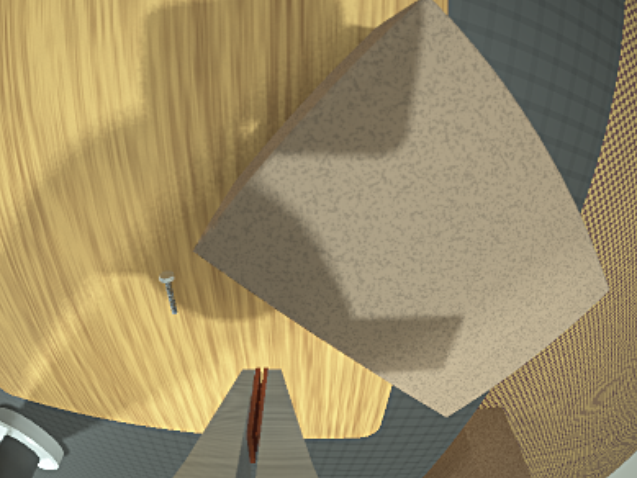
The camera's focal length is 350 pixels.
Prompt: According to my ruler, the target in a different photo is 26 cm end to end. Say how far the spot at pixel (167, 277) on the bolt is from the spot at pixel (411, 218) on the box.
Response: My estimate is 11.2 cm.

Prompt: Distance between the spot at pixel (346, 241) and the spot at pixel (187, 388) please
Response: Roughly 16.3 cm.

